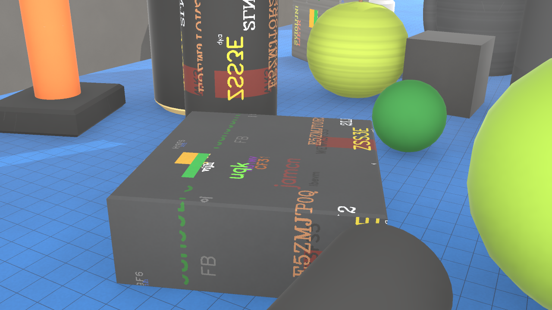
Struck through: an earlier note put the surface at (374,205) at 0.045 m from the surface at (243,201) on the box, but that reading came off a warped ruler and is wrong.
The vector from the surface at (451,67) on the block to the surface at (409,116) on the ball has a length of 0.092 m.
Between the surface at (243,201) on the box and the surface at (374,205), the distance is 0.036 m.
